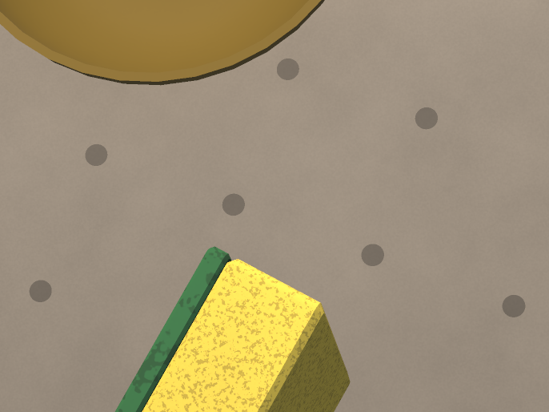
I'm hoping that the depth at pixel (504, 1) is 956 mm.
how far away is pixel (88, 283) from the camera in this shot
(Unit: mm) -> Maybe 1293 mm.
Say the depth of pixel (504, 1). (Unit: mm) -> Around 1303 mm.
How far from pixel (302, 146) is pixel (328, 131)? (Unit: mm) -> Roughly 10 mm in a straight line.
